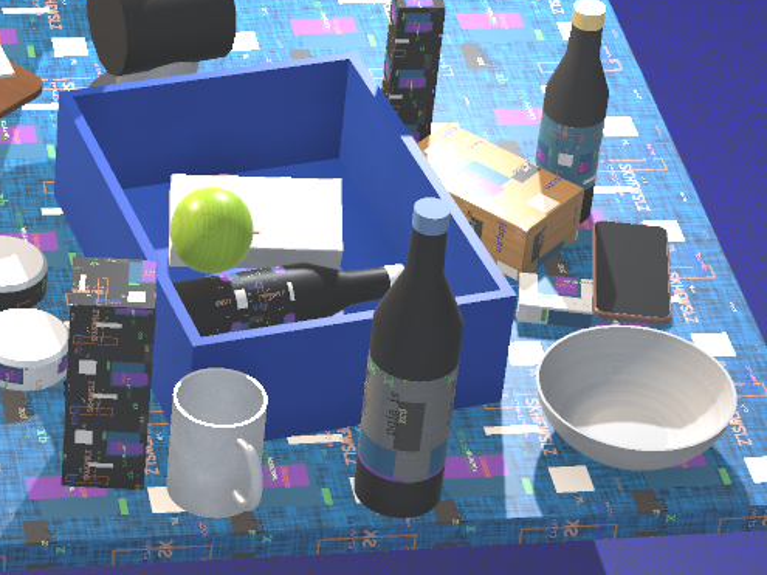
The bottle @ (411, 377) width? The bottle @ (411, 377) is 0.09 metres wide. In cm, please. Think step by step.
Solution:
Real size = 9.0 cm (given)
Answer: 9.0 cm
